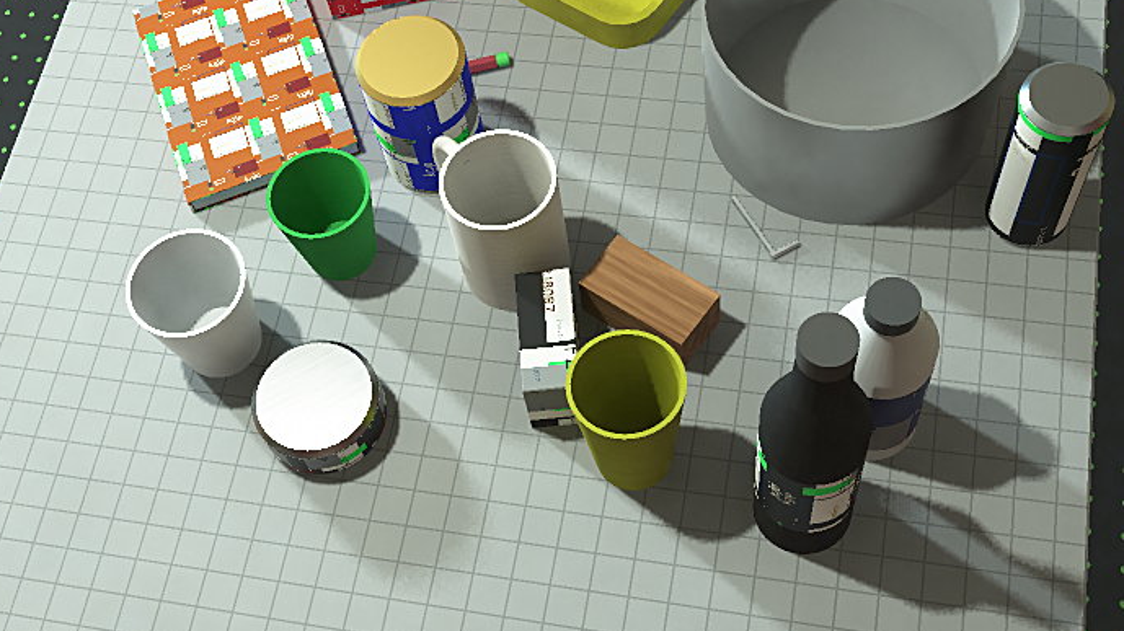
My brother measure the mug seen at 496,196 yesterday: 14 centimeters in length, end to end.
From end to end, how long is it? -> 14 centimeters
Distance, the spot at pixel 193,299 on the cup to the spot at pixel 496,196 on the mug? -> 31 centimeters
